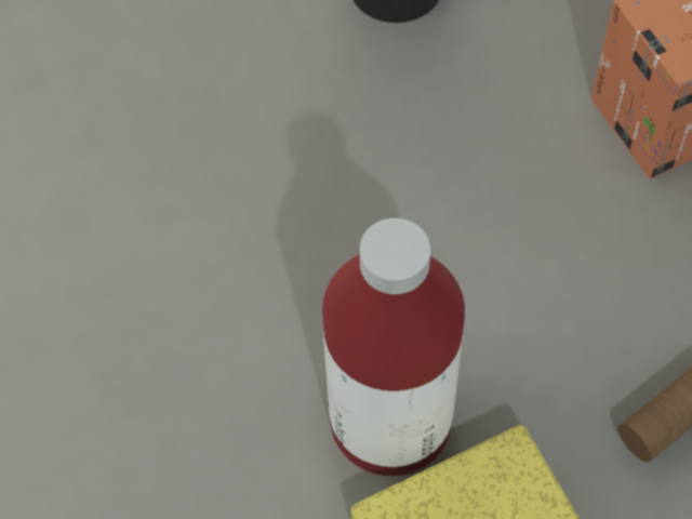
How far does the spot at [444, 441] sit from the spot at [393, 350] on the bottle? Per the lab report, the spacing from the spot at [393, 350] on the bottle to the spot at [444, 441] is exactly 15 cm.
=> 15 cm
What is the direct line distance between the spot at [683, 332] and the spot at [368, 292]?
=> ~26.6 cm
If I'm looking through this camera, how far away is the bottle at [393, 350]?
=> ~69.7 cm
